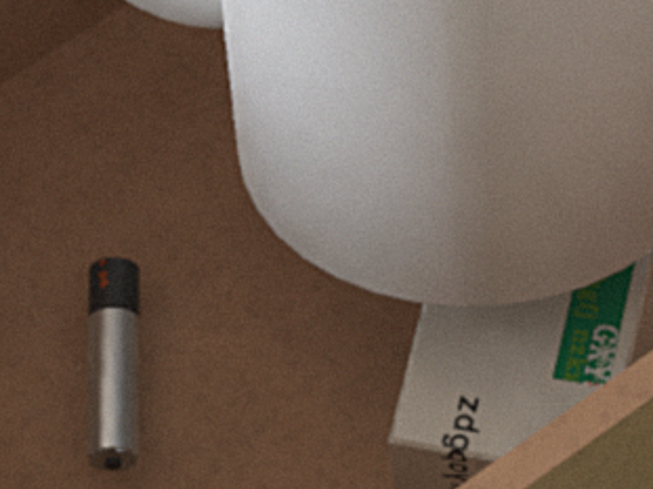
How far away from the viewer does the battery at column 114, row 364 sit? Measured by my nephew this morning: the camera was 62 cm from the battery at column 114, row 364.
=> 62 cm.
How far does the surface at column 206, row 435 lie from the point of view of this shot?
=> 62.2 cm.
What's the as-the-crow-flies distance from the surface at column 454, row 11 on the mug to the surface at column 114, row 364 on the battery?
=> 11.7 cm.
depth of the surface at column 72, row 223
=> 64.5 cm.
